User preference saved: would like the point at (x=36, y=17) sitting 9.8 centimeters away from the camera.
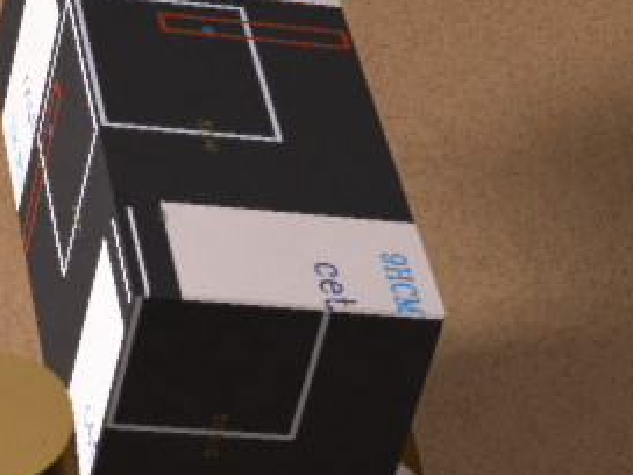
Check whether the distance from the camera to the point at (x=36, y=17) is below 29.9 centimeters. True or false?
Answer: false
